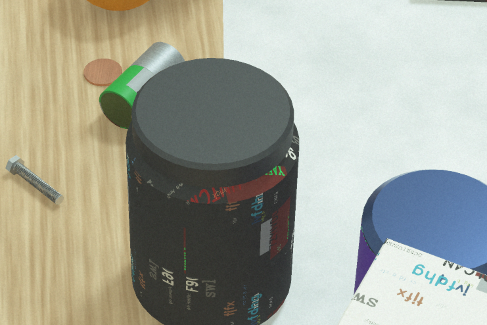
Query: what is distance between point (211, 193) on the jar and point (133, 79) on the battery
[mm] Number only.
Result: 183
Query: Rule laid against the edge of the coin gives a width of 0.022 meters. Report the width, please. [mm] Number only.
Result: 22
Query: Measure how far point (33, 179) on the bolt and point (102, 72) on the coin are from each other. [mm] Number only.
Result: 97
